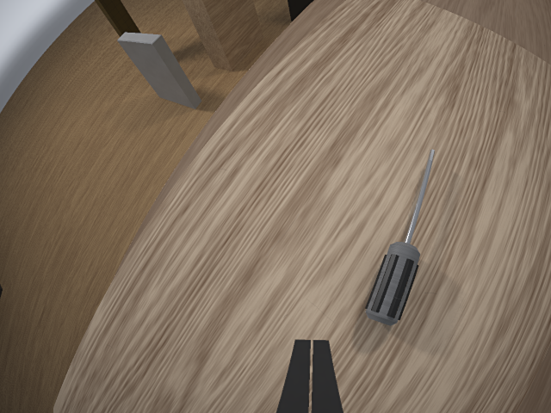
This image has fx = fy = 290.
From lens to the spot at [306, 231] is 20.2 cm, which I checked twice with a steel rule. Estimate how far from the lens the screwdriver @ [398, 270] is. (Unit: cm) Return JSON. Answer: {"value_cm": 15.9}
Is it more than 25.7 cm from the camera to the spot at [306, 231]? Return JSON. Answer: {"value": false}
